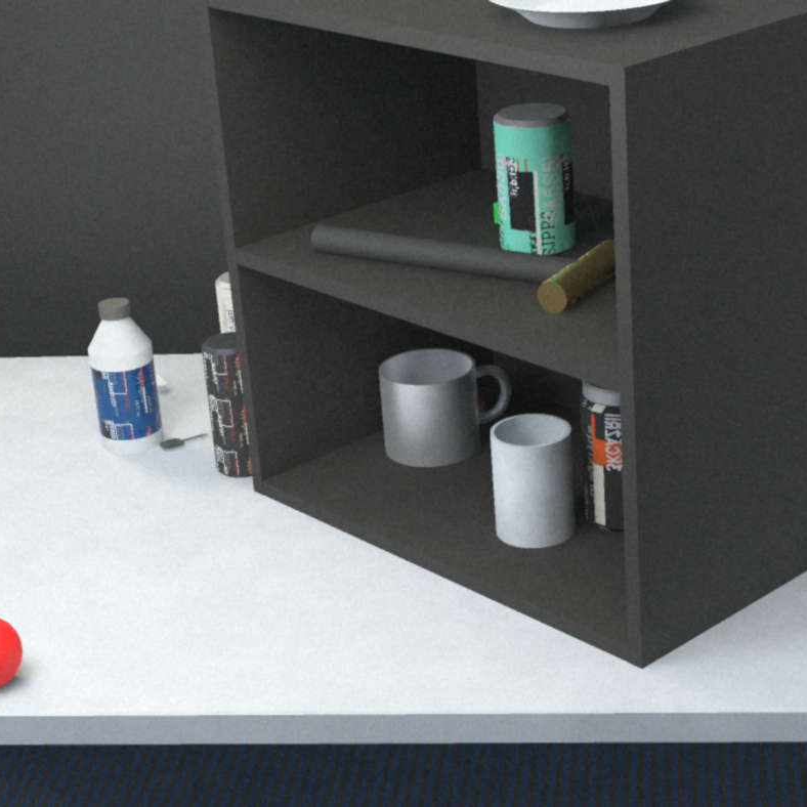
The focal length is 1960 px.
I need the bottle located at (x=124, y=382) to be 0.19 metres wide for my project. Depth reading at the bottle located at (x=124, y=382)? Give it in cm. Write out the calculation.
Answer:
Real span ≈ 6.1 cm
Edges: (92, 380), (155, 371)
Span in the image = √((155 - 92)² + (380 - 371)²) = 64 px
Depth = focal length × real span / span in the image = 1960 × 6.1 / 64 = 186.8 cm
